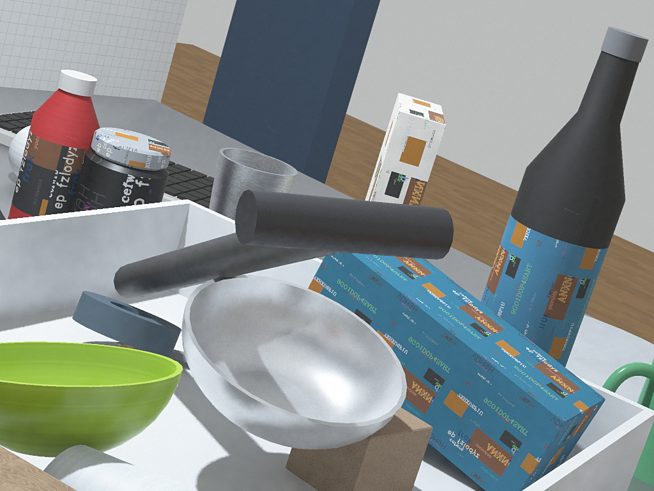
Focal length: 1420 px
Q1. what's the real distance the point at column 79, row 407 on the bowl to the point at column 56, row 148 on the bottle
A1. 525 mm

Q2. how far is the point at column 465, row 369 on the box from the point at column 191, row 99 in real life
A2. 4987 mm

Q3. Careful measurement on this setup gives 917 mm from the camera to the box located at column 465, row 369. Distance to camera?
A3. 917 mm

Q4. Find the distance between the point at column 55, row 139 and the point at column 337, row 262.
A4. 312 mm

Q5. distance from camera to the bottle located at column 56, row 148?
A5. 1153 mm

